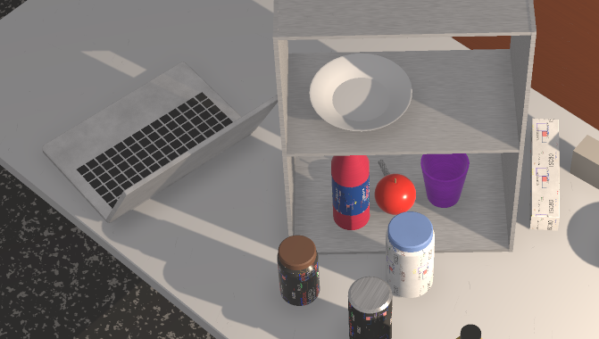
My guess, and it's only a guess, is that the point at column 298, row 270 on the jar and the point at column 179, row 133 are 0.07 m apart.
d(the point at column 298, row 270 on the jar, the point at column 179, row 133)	0.41 m
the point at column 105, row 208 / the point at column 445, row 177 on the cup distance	0.56 m
